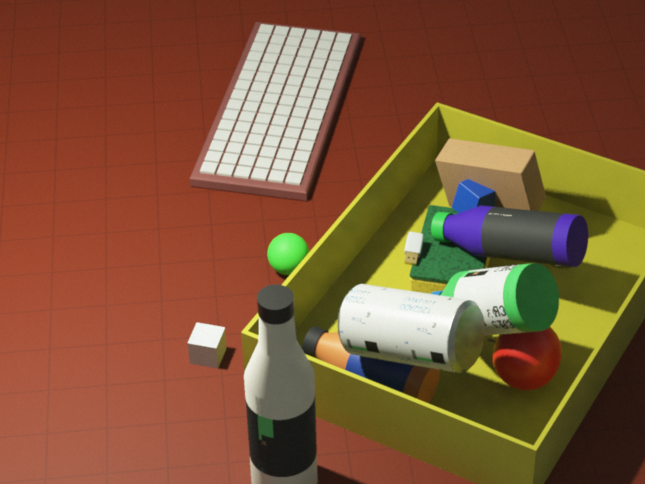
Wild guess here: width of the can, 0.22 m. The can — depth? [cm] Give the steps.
Actual span ≈ 6.4 cm
Edge pixels: (405, 363), (416, 292)
Span in pixels = √((416 − 405)² + (363 − 292)²) = 72 px
Focal length ≈ 1690 px
Depth = focal length × actual span ÷ span in pixels = 1690 × 6.4 ÷ 72 = 150.2 cm
